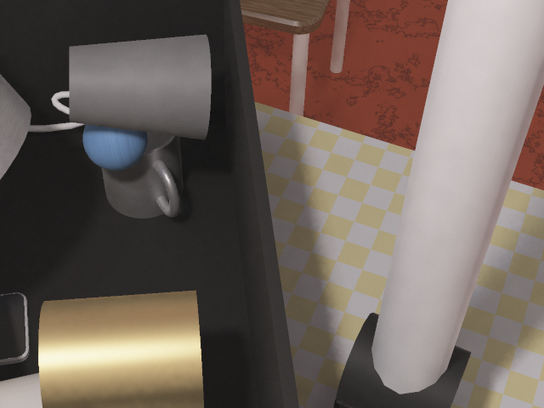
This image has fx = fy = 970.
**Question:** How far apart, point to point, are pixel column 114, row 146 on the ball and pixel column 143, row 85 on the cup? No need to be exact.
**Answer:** 0.08 m.

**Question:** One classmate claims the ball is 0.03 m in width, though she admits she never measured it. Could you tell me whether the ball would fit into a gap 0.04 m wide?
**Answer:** No.

